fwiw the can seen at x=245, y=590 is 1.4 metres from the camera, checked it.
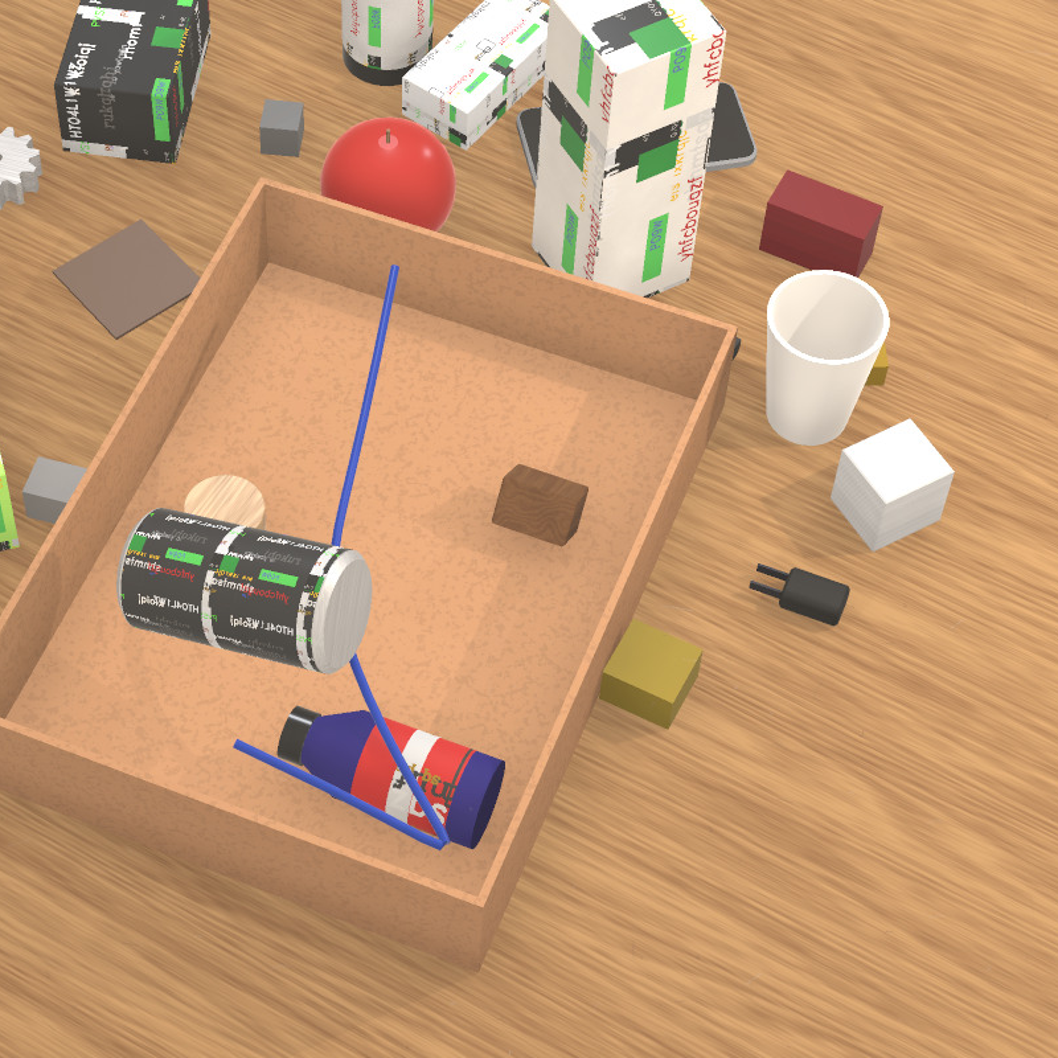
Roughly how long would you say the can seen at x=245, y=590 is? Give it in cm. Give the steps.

Depth = 140.0 cm (your figure)
Opposite edges: (121, 559), (368, 618)
Size in the image = √((368 - 121)² + (618 - 559)²) = 254 px
Focal length ≈ 2660 px
Physical size = depth × size in the image / focal length = 140.0 × 254 / 2660 = 13.4 cm
